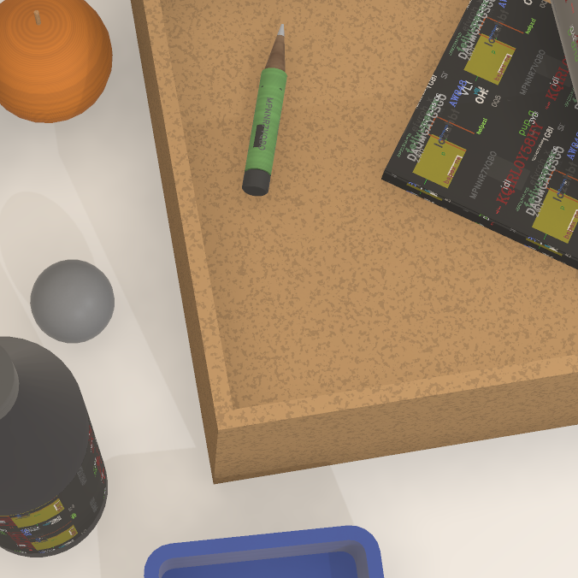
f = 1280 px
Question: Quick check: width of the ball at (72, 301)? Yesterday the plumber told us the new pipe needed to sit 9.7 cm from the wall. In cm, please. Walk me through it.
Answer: Distance from the camera ~ 64.1 cm
Edge pixels: (35, 283), (109, 320)
Size in the image = sqrt((109 - 35)**2 + (320 - 283)**2) = 83 px
Physical size = distance from the camera * size in the image / focal length = 64.1 * 83 / 1280 = 4.2 cm
